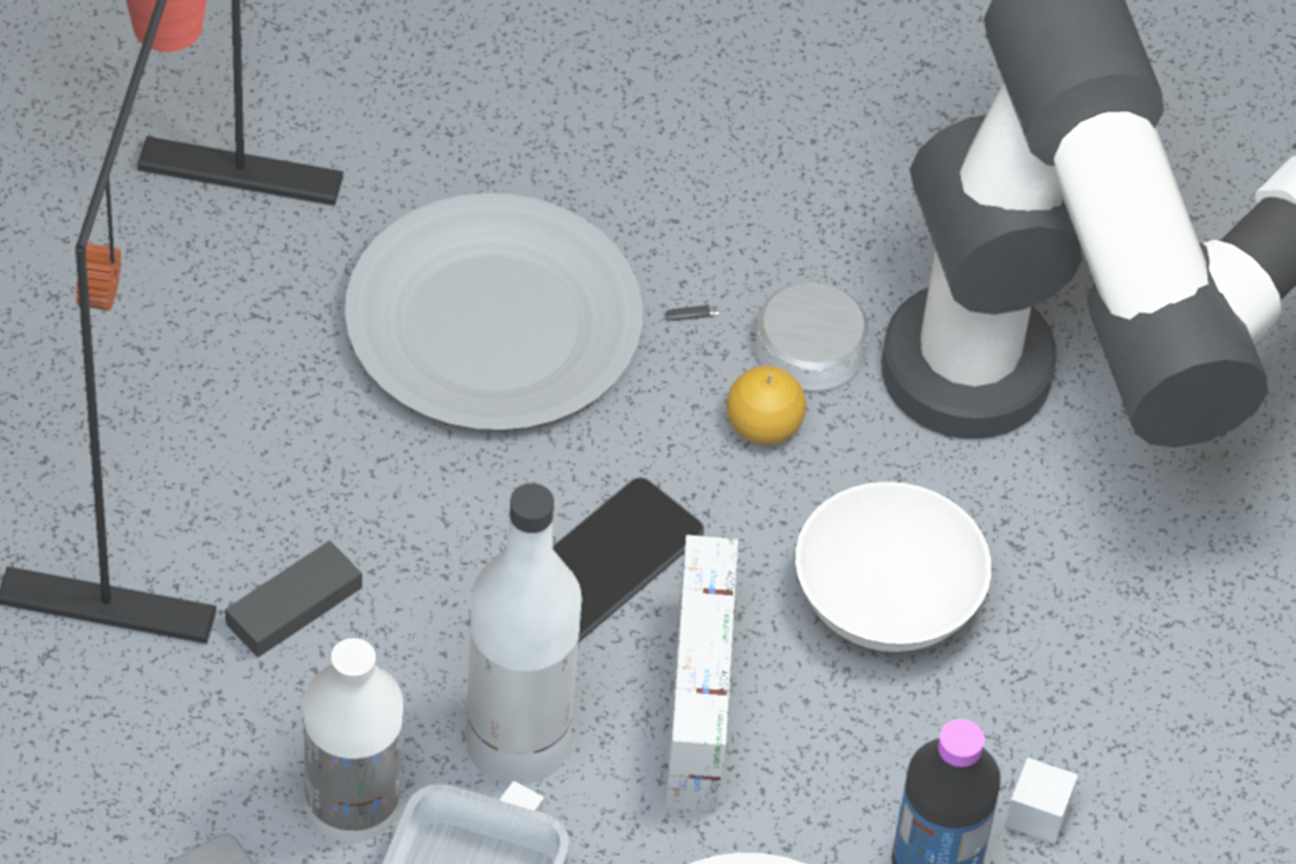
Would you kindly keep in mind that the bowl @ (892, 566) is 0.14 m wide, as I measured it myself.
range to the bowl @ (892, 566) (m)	3.46
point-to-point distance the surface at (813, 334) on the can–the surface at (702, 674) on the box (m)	0.36
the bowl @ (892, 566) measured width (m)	0.14
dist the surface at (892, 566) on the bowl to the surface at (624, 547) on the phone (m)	0.2
